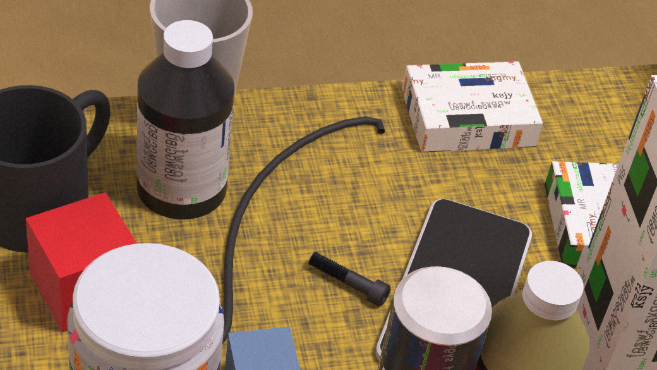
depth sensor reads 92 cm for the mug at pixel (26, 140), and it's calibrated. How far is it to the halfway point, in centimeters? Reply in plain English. That comes to 46 centimeters.
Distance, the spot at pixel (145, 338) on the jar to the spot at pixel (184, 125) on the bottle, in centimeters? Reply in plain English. A string stretched from the spot at pixel (145, 338) on the jar to the spot at pixel (184, 125) on the bottle would measure 22.2 centimeters.
